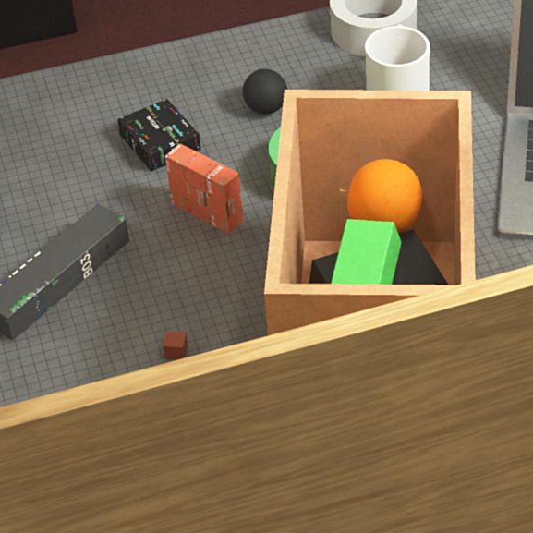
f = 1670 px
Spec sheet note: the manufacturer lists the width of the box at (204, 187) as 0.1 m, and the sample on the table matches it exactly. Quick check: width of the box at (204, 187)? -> 0.1 m
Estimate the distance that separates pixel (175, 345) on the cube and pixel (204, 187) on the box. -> 0.2 m
